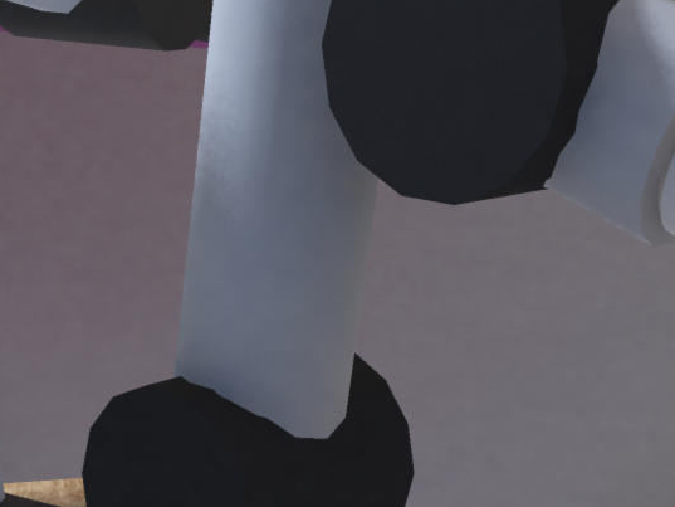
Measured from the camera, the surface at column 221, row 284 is 52 cm away.
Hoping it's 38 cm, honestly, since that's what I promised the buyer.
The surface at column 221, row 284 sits 52 cm from the camera.
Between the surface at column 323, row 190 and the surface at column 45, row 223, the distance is 156 cm.
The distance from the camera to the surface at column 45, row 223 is 201 cm.
